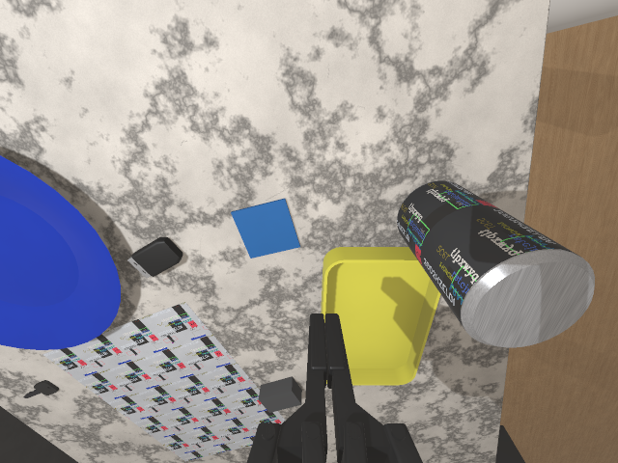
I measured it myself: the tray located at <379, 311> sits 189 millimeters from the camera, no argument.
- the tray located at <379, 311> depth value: 189 millimeters
